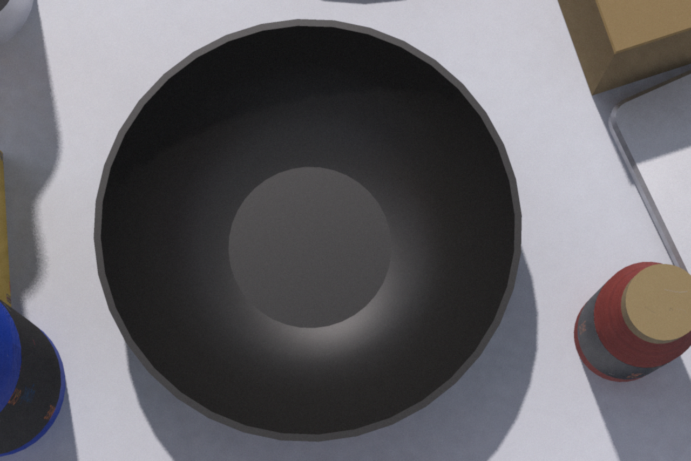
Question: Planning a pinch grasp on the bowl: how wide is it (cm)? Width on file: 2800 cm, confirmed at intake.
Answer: I think there's been a mix-up: it looks like 18 cm, not 2800 cm.

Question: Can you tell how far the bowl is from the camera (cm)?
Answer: 88.9 cm

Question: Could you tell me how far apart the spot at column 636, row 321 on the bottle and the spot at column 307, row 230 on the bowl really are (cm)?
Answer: 18.3 cm

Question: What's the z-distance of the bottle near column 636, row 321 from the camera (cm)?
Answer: 76.6 cm

